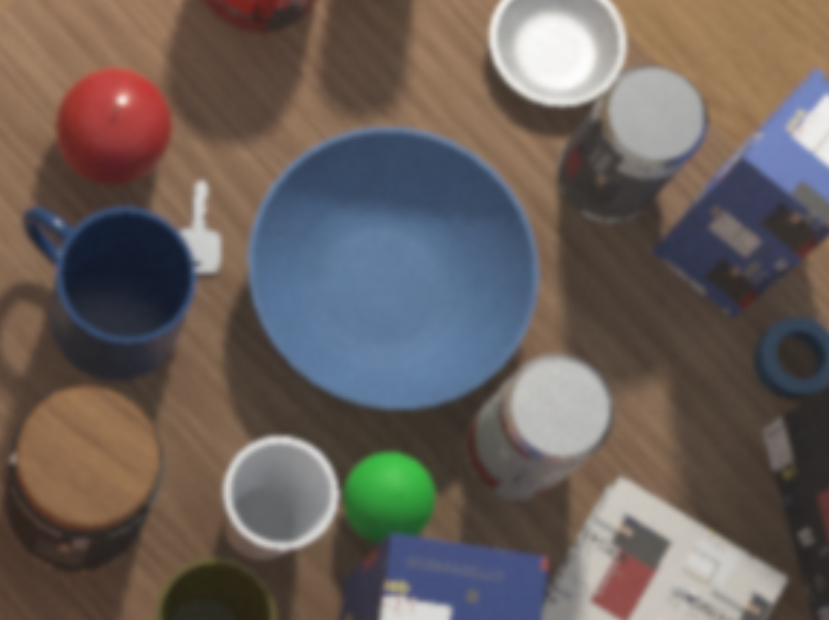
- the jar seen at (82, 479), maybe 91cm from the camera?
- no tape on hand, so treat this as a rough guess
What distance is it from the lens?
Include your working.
Actual span ≈ 8.4 cm
Endpoints: (10, 470), (157, 489)
Span in the image = √((157 - 10)² + (489 - 470)²) = 148 px
Focal length ≈ 2600 px
Depth = focal length × actual span / span in the image = 2600 × 8.4 / 148 = 147.6 cm
